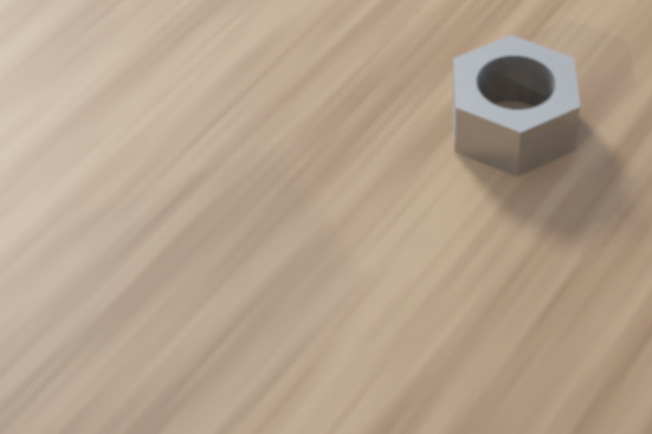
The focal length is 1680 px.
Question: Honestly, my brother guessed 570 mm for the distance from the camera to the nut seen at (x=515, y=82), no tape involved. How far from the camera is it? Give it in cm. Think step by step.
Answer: Actual size ≈ 2.0 cm
Opposite edges: (452, 106), (579, 106)
Size in pixels = 579 - 452 = 127 px
Distance = focal length × actual size / size in pixels = 1680 × 2.0 / 127 = 26.5 cm
